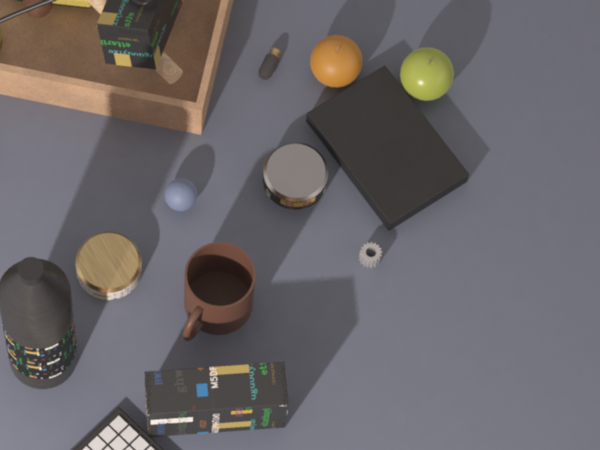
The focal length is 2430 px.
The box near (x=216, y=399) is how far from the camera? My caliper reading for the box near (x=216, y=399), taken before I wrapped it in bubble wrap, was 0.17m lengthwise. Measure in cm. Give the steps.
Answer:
True span = 17.0 cm (from the question)
Endpoints: (145, 404), (287, 394)
Apparent span = √((287 - 145)² + (404 - 394)²) = 142 px
Distance from the camera = focal length × true span / apparent span = 2430 × 17.0 / 142 = 290.9 cm
